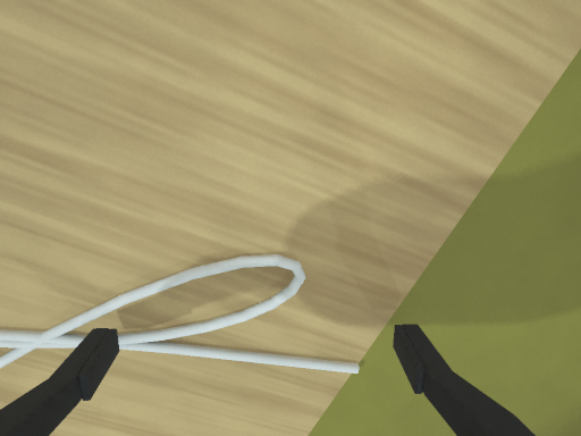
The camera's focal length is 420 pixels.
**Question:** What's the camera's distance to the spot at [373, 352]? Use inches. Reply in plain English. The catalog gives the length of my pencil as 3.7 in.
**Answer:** It's 6.8 in away.

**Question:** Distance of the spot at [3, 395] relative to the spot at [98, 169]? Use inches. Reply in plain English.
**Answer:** Approximately 4.5 in.

